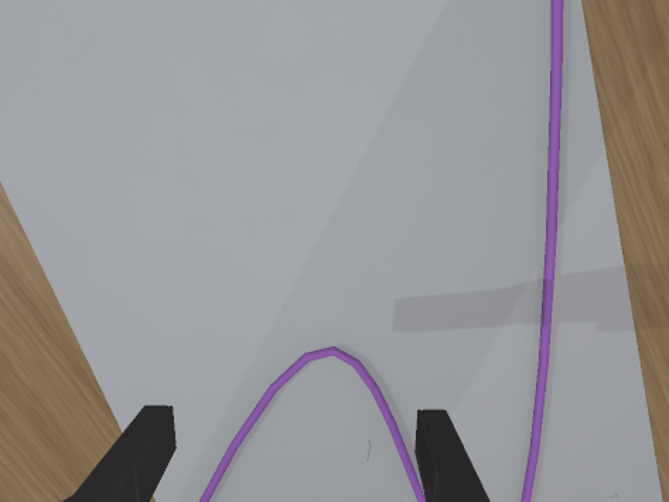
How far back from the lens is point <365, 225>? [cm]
16.5 centimeters.
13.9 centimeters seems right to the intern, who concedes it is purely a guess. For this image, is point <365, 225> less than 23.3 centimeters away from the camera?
Yep.
